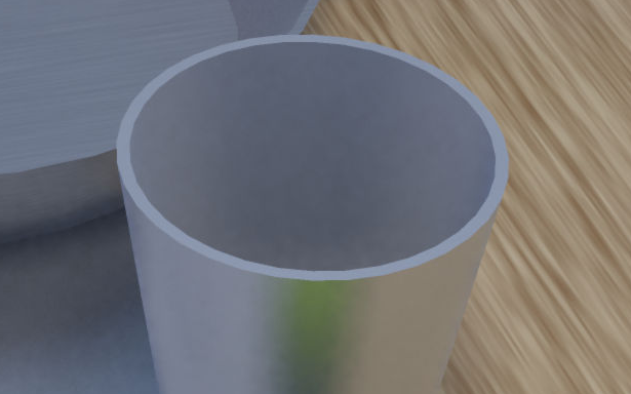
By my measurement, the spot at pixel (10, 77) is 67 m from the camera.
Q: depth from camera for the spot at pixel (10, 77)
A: That 67 m doesn't fit this picture. I'd estimate 67 cm.
